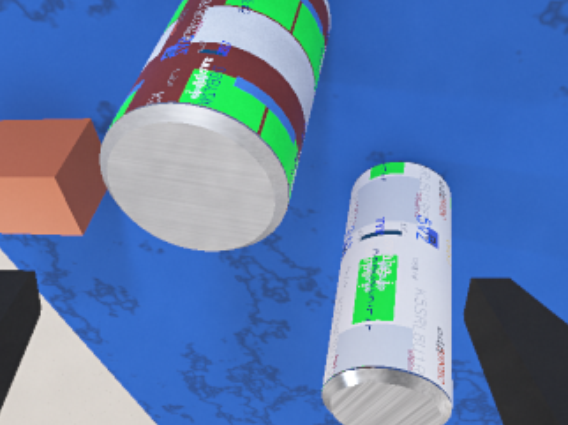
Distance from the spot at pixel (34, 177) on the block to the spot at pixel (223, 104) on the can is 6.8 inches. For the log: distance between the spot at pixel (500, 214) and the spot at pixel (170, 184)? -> Approx. 8.5 inches
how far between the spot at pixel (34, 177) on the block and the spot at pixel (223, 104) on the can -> 6.8 inches
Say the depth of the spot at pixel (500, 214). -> Approx. 14.6 inches
